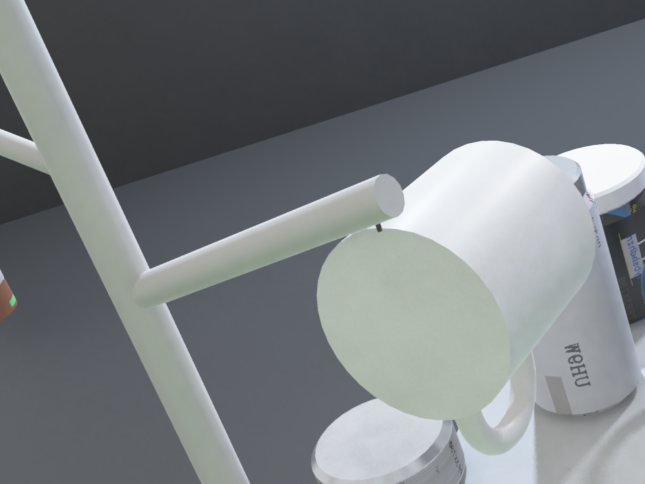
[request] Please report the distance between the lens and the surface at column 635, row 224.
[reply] about 0.67 m
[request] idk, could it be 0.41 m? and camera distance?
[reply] about 0.67 m
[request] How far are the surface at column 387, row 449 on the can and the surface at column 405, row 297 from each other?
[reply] about 0.28 m
